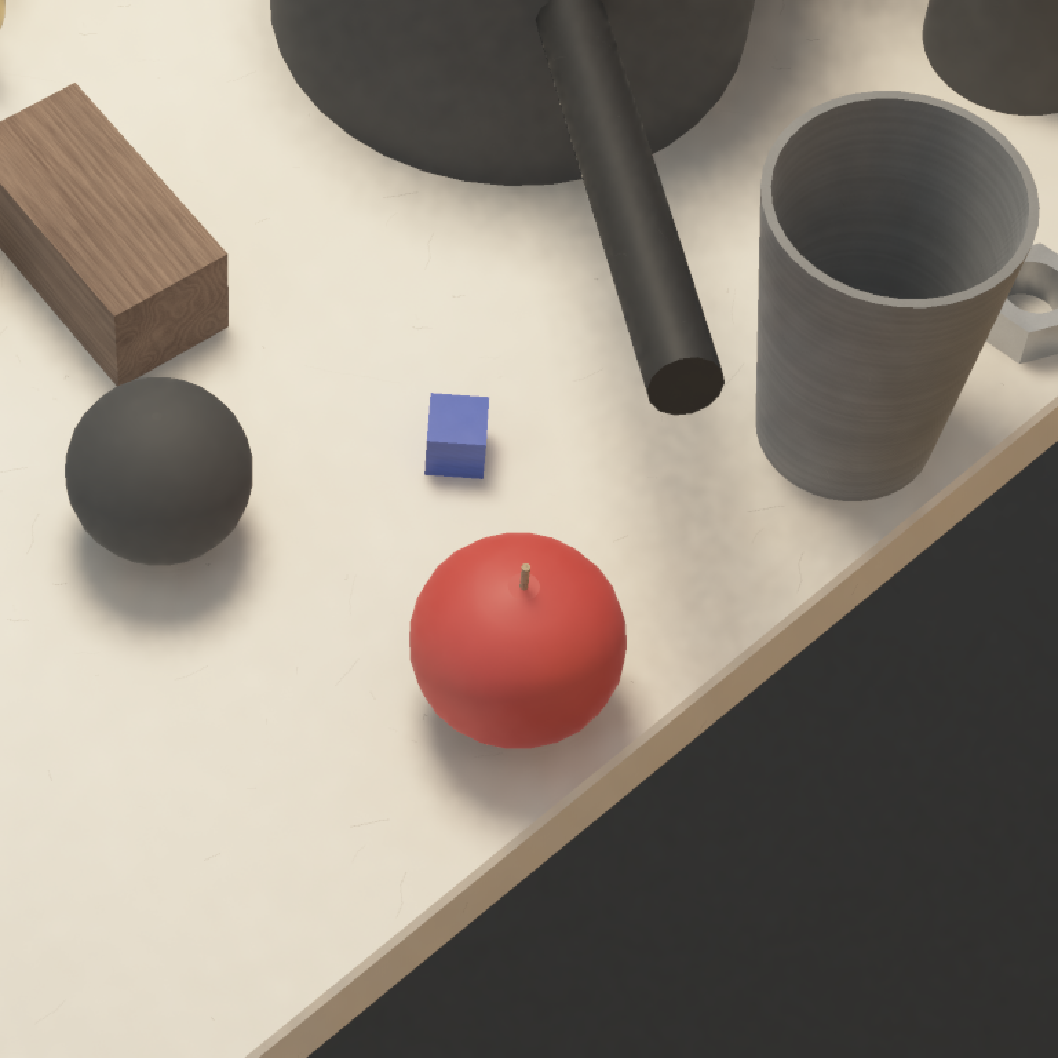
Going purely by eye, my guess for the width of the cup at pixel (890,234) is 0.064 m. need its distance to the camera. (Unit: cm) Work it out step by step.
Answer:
Physical size ≈ 7.3 cm
Edge pixels: (759, 239), (981, 346)
Size in pixels = sqrt((981 - 759)^2 + (346 - 239)^2) = 246 px
Focal length ≈ 3450 px
Depth = focal length * physical size / size in pixels = 3450 * 7.3 / 246 = 102.4 cm
